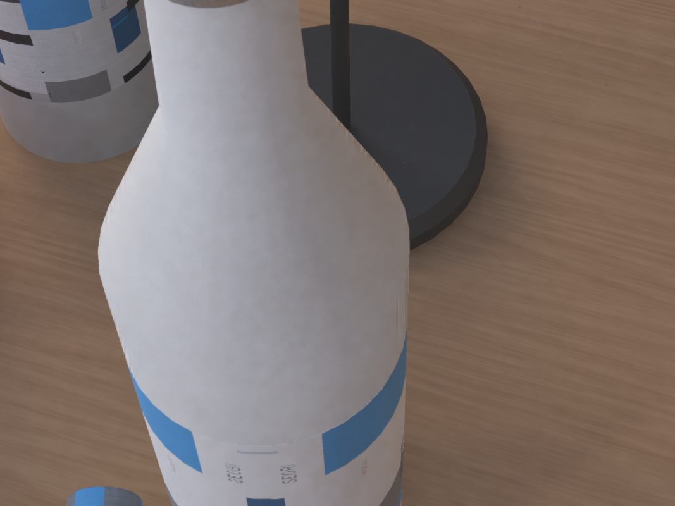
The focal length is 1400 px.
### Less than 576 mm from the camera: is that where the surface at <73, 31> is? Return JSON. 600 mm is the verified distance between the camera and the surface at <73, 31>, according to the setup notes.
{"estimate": false}

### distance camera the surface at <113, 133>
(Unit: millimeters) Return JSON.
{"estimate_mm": 664}

